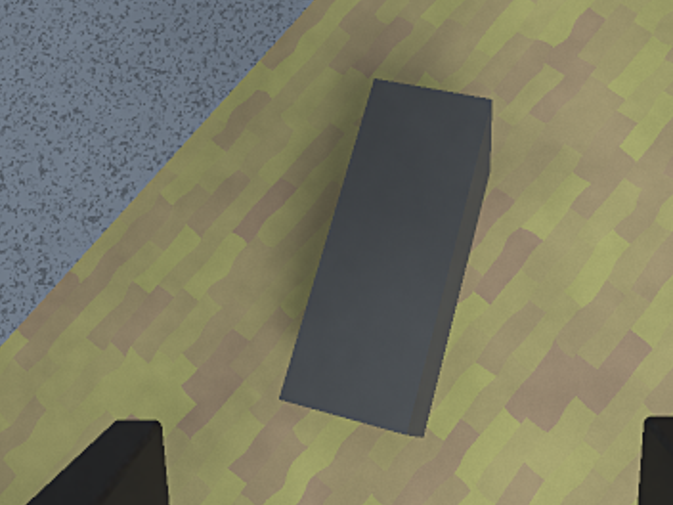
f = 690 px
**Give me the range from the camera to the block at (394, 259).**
~27.2 centimetres

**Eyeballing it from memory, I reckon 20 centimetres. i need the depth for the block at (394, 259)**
~27.2 centimetres

